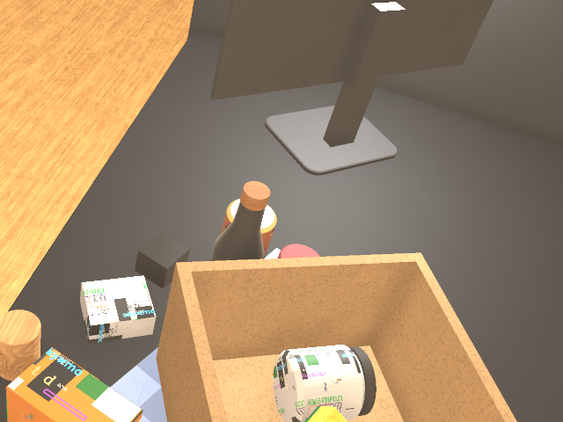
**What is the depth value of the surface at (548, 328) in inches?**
40.3 inches or so.

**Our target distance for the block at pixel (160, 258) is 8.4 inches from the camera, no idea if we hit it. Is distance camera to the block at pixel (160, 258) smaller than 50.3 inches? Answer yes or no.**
Yes.

